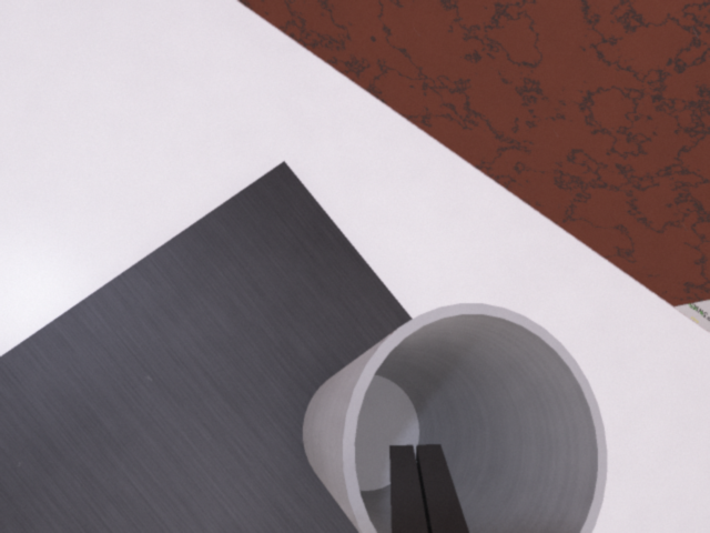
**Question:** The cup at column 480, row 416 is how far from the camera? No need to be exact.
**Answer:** About 21 cm

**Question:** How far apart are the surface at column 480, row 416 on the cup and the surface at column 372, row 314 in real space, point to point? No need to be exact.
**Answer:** About 7 cm

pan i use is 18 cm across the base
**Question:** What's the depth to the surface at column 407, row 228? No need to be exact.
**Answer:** About 27 cm

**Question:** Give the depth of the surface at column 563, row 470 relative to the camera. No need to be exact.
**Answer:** About 17 cm

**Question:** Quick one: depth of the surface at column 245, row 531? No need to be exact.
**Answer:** About 22 cm

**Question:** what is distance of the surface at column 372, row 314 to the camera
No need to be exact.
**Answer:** About 26 cm

